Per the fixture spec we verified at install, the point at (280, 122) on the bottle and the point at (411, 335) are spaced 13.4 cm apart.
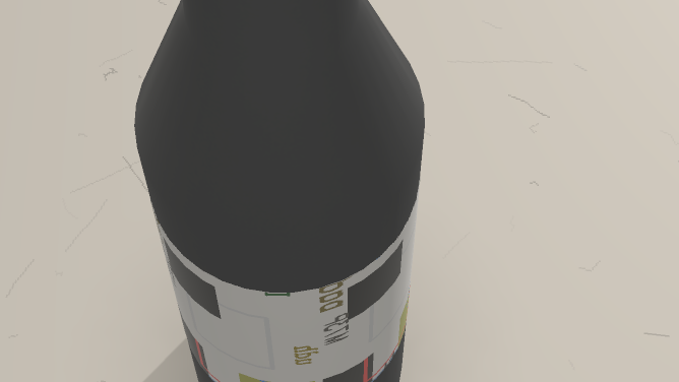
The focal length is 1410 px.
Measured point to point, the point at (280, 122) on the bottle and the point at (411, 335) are 13.4 cm apart.
